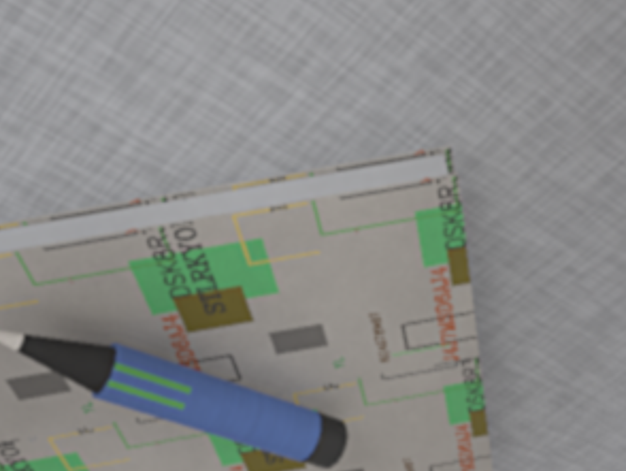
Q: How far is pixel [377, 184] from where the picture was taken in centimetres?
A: Depth: 22.7 cm.
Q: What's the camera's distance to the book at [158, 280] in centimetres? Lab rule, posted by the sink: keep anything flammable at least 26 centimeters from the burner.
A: Close to 24 cm.
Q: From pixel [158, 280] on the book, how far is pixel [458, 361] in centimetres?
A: Close to 8.5 cm.
